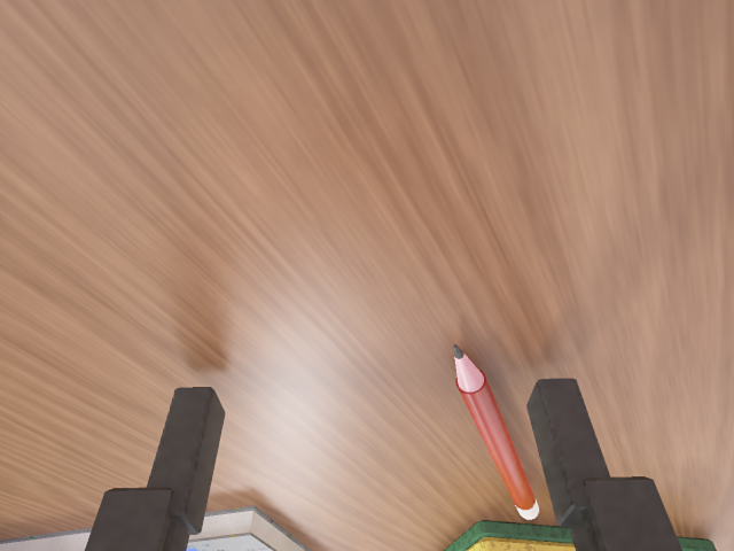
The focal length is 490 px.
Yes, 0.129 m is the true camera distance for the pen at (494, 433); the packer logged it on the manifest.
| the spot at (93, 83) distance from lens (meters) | 0.069 |
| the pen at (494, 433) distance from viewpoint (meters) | 0.129 |
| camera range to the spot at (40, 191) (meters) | 0.082 |
